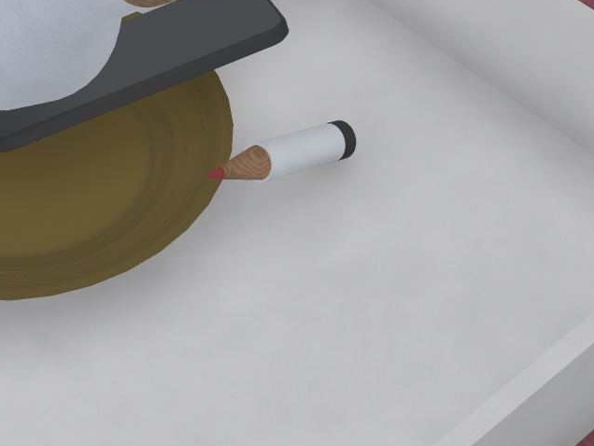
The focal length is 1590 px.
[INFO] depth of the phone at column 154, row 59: 73.2 cm.
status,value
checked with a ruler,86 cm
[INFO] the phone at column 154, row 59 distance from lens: 86 cm.
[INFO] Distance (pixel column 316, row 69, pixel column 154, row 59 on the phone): 11.6 cm.
